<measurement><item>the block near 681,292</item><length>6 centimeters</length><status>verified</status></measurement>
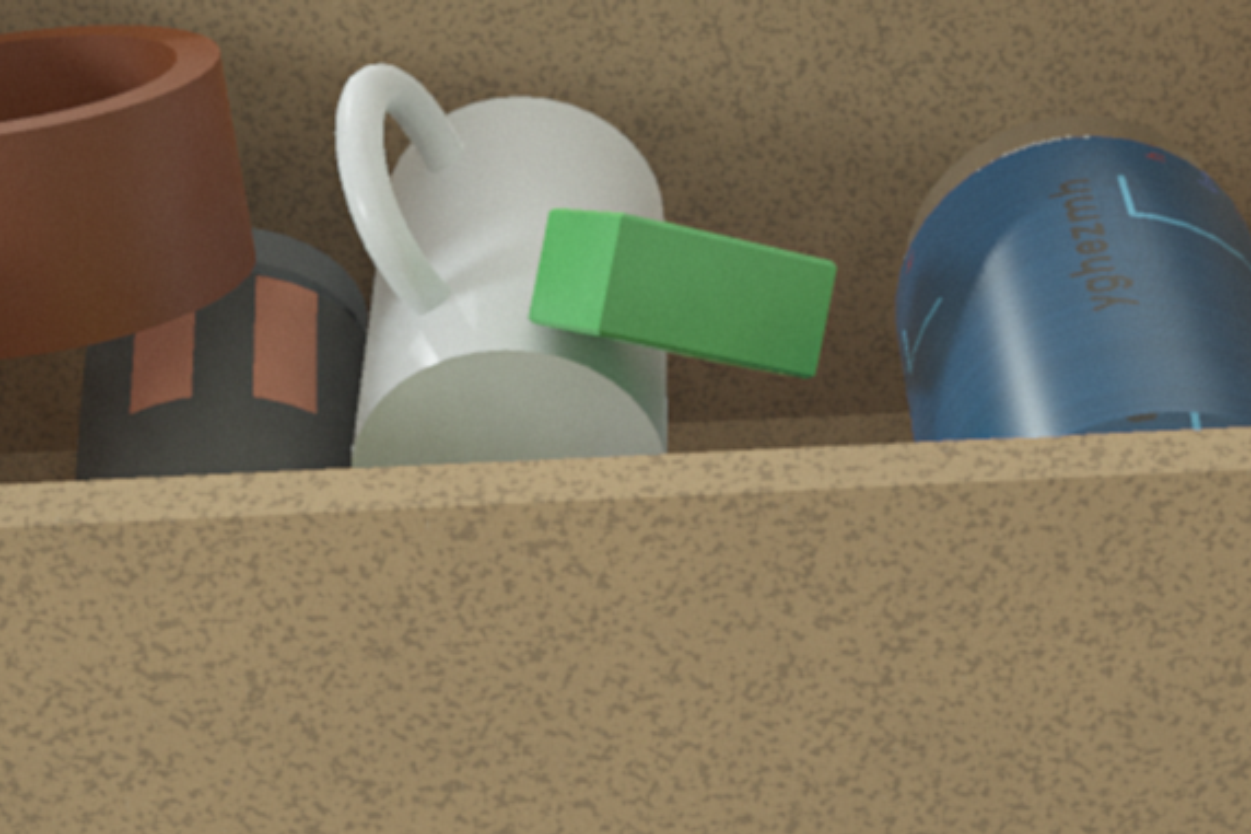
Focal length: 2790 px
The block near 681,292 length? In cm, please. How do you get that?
Real span = 6.0 cm (given)
So the length is 6.0 cm.
